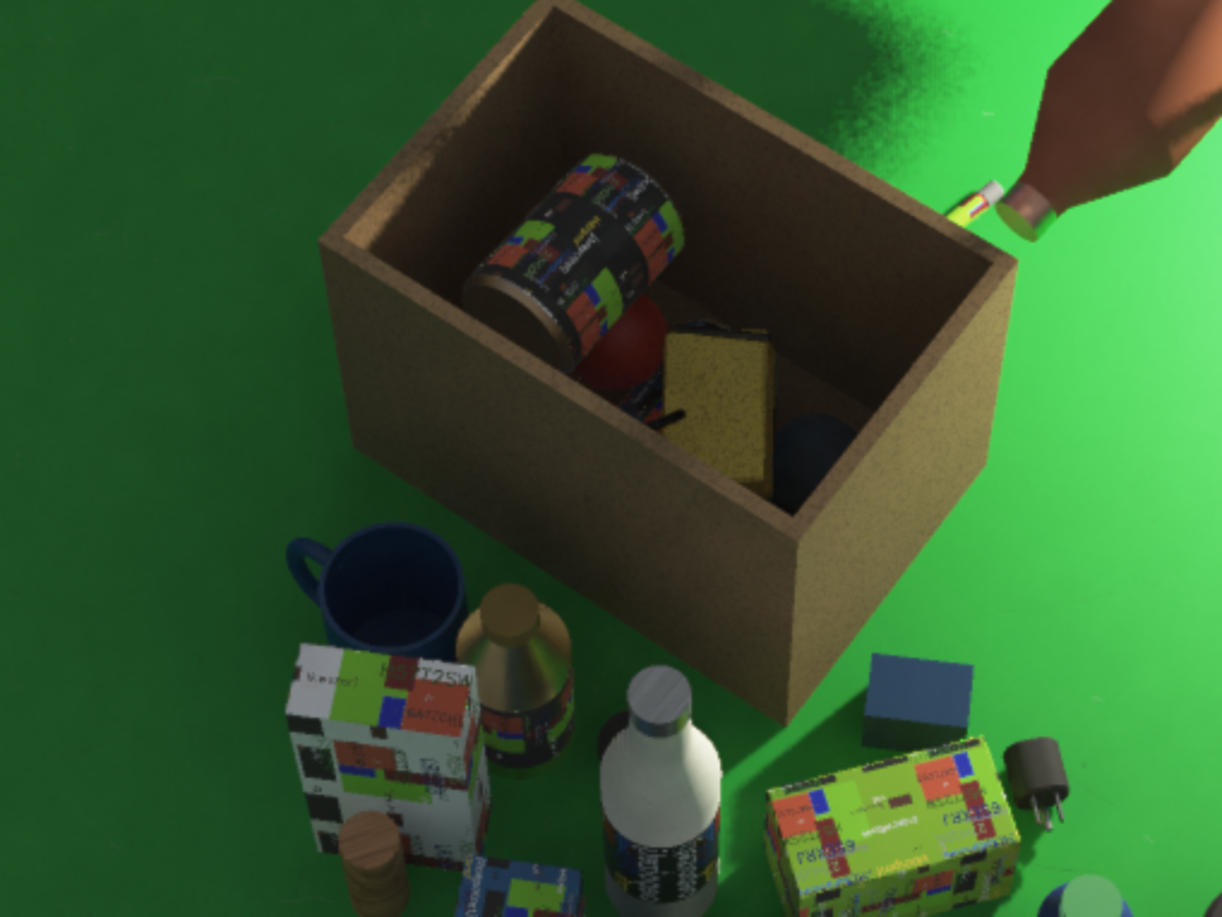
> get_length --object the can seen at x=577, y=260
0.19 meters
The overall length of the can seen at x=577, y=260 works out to 0.19 meters.
